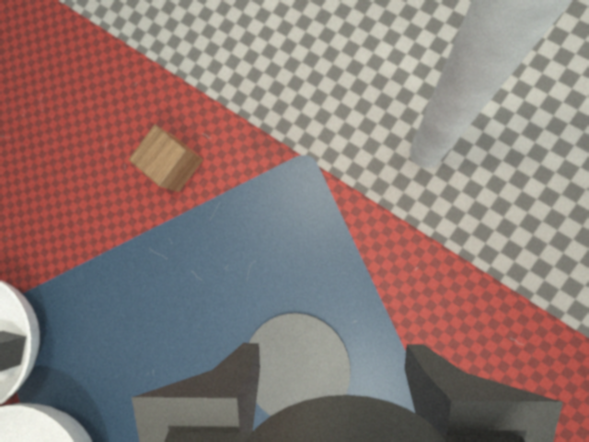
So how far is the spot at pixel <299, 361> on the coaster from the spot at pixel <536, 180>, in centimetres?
94.5 cm
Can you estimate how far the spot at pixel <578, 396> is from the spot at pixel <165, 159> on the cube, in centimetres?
41.3 cm
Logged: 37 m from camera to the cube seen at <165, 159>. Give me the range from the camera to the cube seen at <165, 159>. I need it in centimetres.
That 37 m doesn't fit this picture. I'd estimate 36.7 cm.
